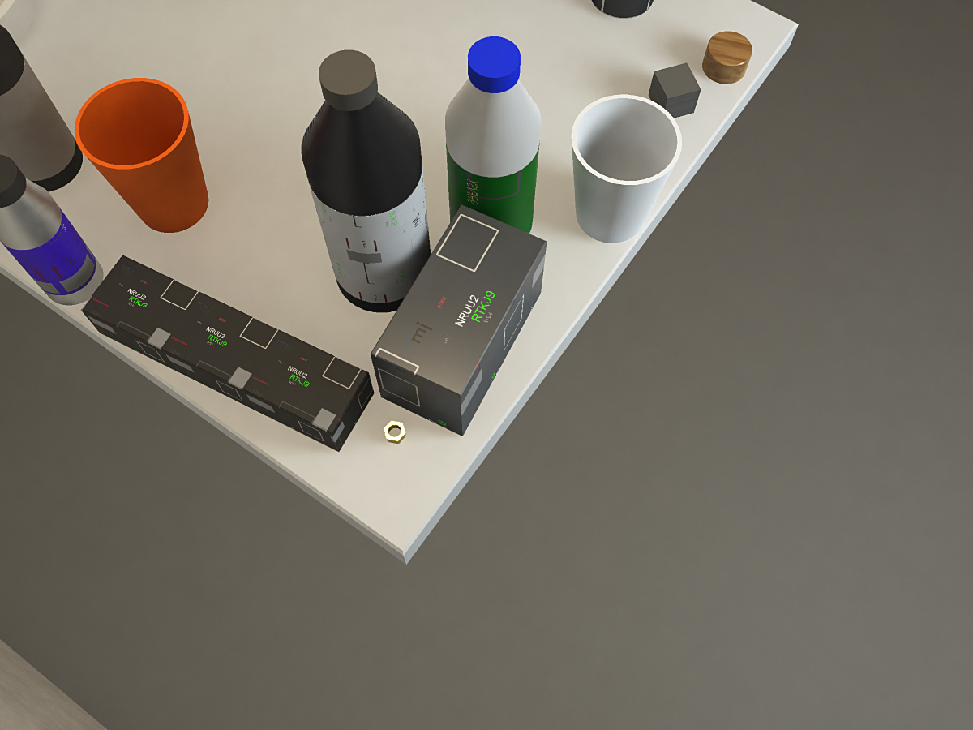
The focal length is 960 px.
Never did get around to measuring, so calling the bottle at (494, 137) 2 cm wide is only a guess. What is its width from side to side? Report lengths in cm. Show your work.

Depth ≈ 58.6 cm
Edges: (445, 129), (539, 137)
Apparent size = √((539 - 445)² + (137 - 129)²) = 94 px
True size = depth × apparent size / focal length = 58.6 × 94 / 960 = 5.7 cm
